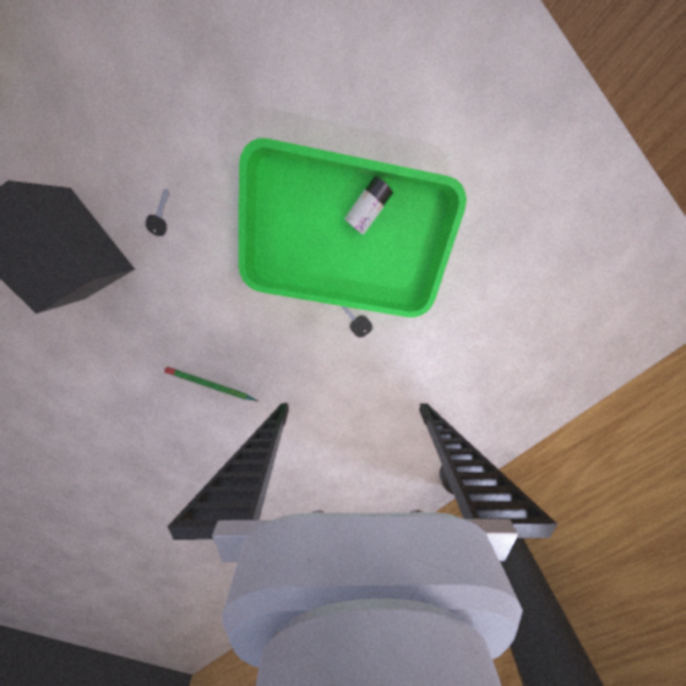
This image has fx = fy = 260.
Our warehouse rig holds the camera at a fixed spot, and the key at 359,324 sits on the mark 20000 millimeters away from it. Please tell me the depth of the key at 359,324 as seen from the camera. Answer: That 20000 millimeters doesn't fit this picture. I'd estimate 345 millimeters.
